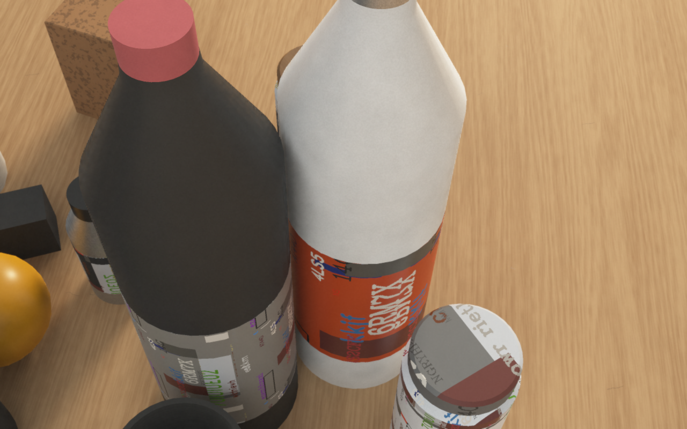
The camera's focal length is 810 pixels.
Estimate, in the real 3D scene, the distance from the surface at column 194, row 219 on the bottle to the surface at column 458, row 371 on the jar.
164 millimeters

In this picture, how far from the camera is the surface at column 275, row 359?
445 millimeters

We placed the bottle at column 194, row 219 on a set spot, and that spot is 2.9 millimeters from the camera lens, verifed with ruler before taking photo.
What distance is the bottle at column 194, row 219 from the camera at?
That 2.9 millimeters doesn't fit this picture. I'd estimate 319 millimeters.

